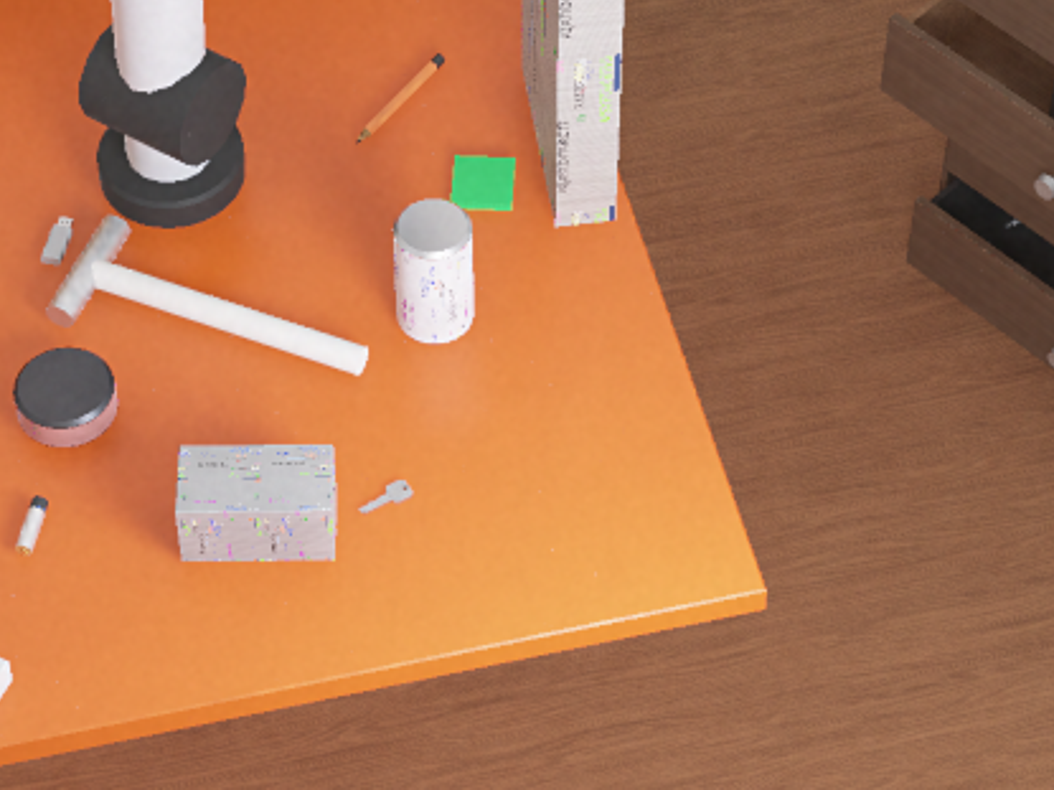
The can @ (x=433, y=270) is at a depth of 2.68 meters.
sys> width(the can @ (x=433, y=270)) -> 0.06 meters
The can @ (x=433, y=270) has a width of 0.06 meters.
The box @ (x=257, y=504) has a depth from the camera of 2.42 meters.
